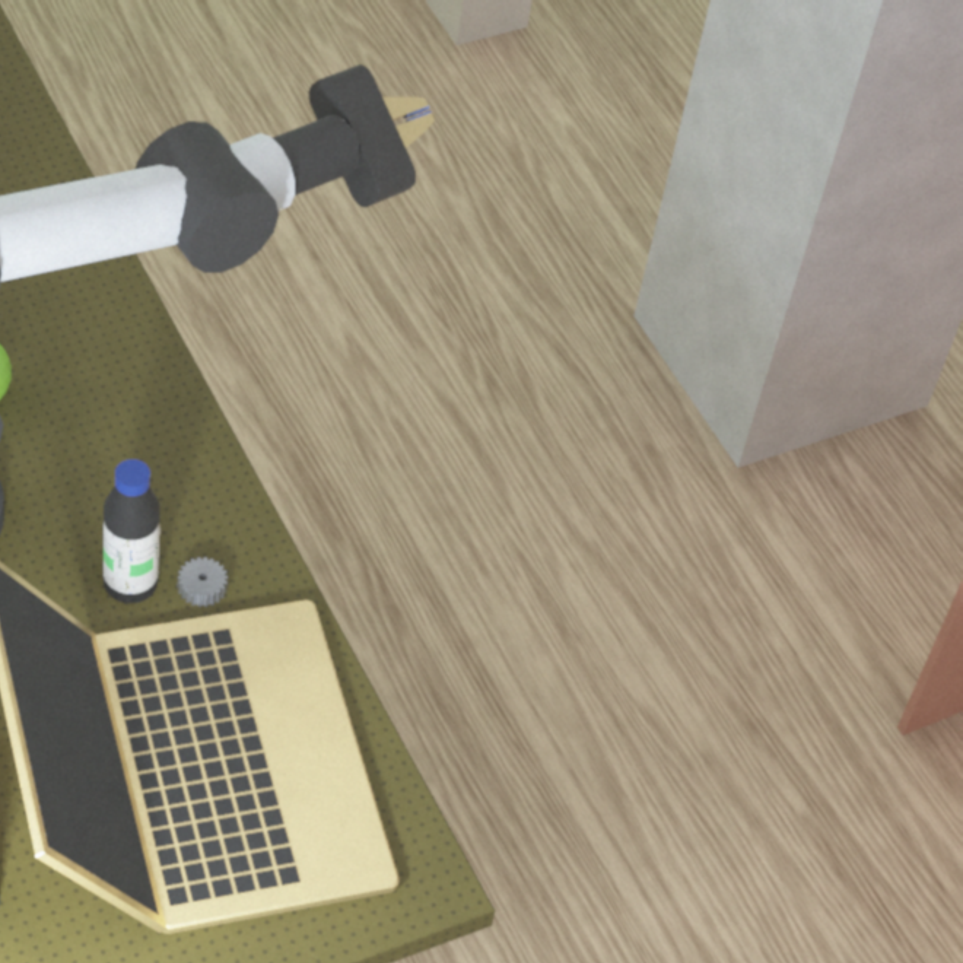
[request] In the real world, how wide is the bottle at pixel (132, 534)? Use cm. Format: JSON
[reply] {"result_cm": 5}
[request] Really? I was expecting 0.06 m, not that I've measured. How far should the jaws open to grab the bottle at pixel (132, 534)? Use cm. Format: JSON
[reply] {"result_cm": 5}
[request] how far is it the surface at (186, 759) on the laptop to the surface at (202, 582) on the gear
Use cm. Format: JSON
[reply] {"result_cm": 19}
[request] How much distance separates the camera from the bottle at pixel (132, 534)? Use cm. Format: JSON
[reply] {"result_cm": 227}
